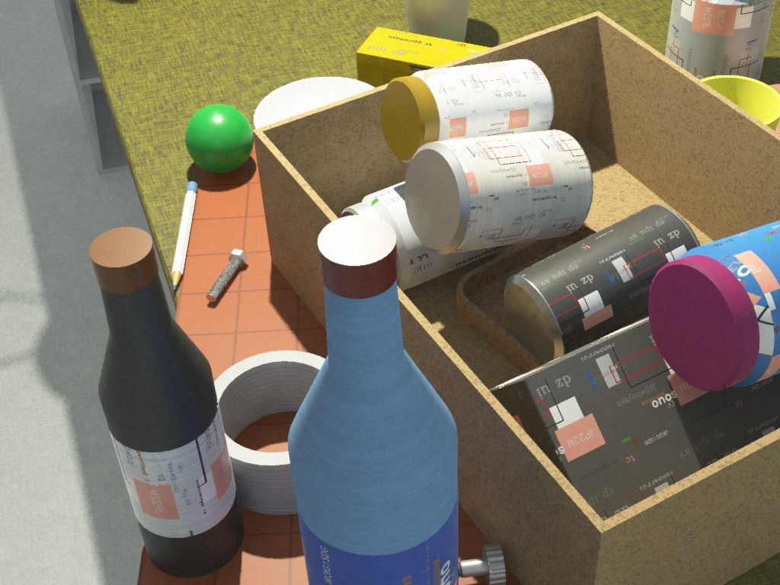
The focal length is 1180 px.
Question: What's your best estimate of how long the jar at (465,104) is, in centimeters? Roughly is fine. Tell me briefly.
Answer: 12 cm, roughly.

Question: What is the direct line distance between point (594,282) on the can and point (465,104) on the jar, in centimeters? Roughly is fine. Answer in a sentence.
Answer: It comes to 15 cm.

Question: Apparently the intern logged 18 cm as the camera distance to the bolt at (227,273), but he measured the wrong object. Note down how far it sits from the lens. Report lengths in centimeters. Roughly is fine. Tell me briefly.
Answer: Approximately 88 cm.

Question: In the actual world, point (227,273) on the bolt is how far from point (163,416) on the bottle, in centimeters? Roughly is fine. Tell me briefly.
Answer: Estimated: 29 cm.

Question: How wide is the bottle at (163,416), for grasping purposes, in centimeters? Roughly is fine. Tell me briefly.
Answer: 6 cm or so.

